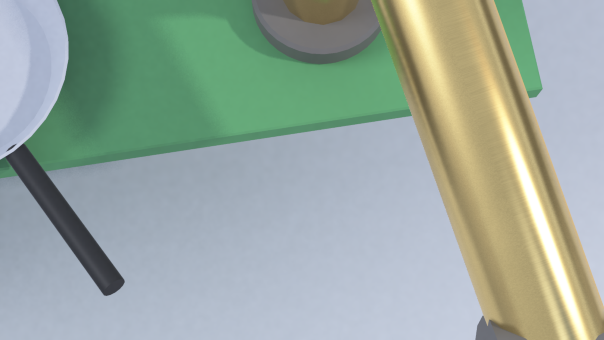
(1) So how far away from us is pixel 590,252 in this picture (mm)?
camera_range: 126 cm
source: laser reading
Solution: 1260 millimeters
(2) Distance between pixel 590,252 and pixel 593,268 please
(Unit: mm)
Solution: 22 millimeters
